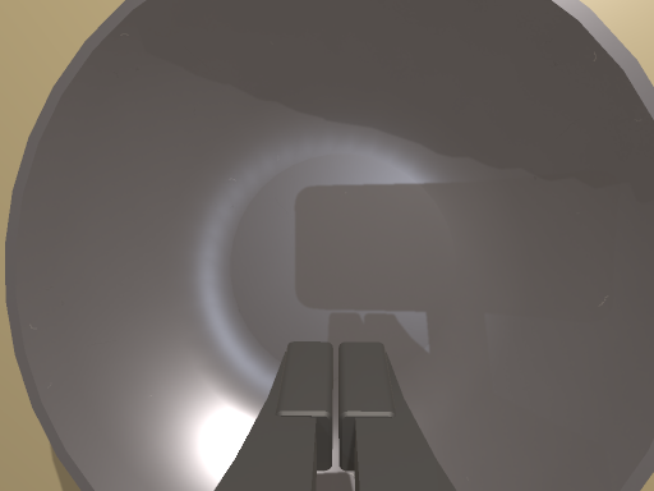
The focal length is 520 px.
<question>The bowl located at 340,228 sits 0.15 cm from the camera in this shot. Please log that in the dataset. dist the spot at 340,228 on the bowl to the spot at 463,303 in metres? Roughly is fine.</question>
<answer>Roughly 0.04m</answer>
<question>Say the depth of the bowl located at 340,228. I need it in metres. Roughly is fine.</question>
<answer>I think there's been a mix-up: it looks like 0.15m, not 0.15 cm.</answer>
